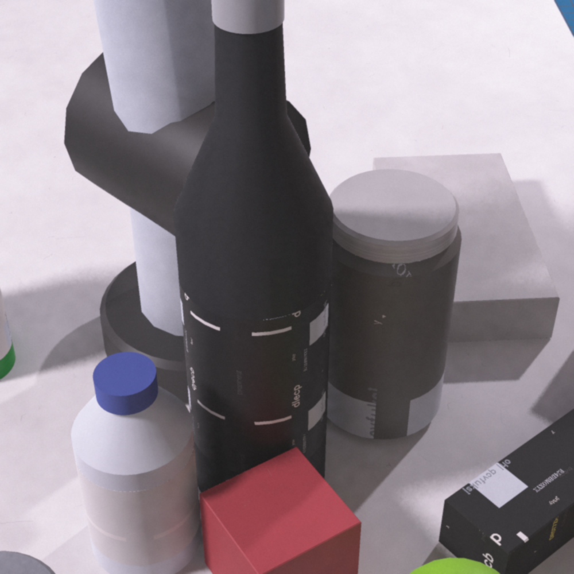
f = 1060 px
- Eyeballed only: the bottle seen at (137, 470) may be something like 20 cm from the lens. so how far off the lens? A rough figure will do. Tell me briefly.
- Maybe 51 cm.
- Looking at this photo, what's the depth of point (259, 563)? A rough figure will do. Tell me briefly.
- 50 cm from the camera.
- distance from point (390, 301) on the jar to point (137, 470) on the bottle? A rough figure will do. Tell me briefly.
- Straight line: 16 cm.
